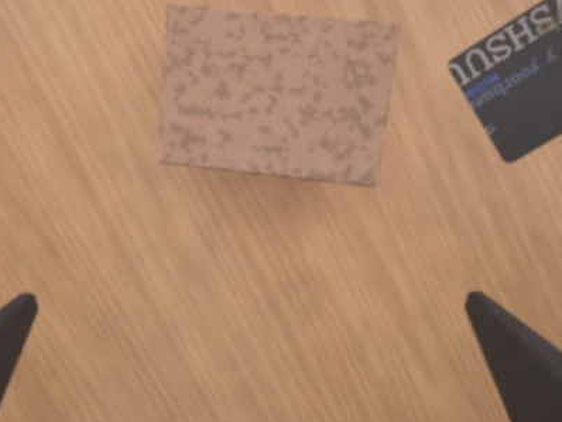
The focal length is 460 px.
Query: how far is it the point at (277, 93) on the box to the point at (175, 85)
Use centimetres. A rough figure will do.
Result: 3
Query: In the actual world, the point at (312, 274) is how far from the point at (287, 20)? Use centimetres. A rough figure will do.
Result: 13
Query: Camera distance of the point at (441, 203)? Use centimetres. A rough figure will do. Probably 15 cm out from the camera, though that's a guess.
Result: 22
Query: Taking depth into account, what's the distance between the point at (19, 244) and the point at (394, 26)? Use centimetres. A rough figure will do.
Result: 21
